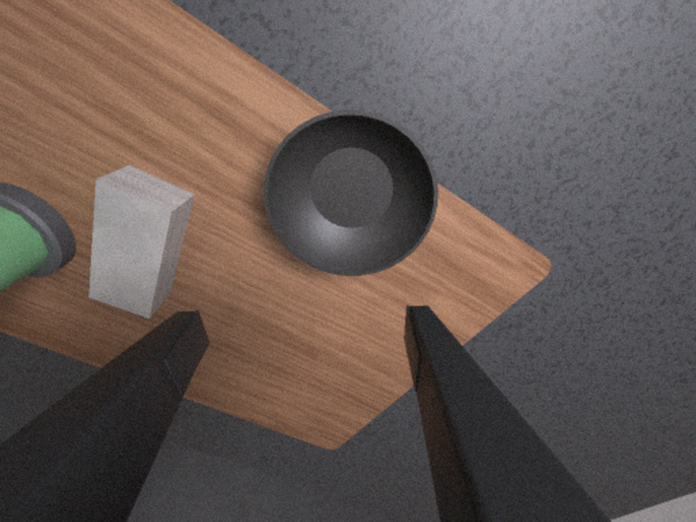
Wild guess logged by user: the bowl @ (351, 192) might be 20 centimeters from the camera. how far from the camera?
~25.8 centimeters

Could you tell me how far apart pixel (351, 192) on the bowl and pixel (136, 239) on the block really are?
~18 centimeters

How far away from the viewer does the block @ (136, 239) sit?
~25.2 centimeters

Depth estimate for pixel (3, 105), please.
~23.7 centimeters

